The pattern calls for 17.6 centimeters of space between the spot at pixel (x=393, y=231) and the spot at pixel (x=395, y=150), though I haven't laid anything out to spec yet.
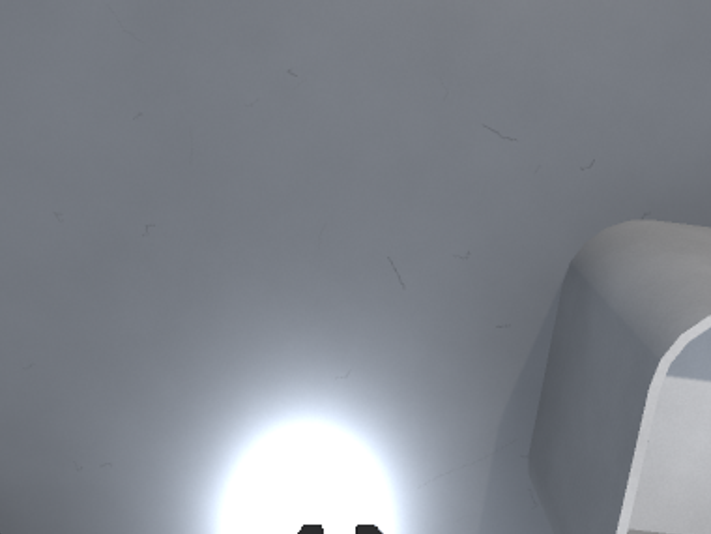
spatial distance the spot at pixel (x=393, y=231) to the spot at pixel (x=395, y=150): 2.3 centimeters.
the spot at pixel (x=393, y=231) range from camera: 27 centimeters.
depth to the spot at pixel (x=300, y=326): 27.7 centimeters.
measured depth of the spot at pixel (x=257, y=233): 26.9 centimeters.
